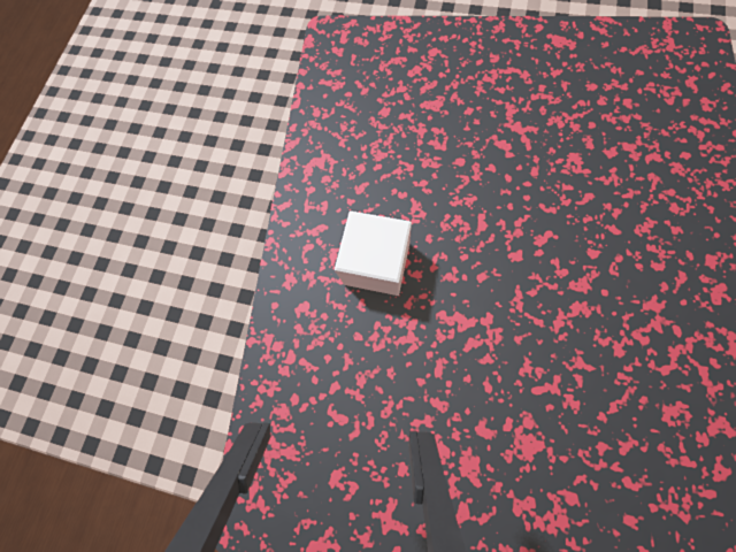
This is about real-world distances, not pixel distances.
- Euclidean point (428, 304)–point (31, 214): 31 centimetres
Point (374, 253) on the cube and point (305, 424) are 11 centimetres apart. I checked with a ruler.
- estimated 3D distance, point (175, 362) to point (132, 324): 4 centimetres
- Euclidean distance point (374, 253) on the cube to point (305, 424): 11 centimetres
